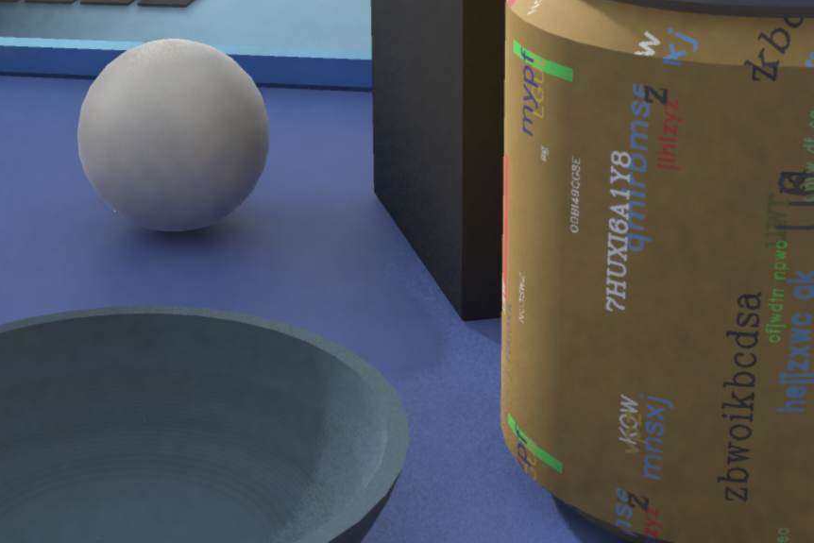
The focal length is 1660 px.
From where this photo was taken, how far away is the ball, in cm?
34.6 centimetres
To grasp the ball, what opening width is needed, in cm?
4.1 centimetres
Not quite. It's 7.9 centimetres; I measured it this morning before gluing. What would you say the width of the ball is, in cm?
7.9 centimetres
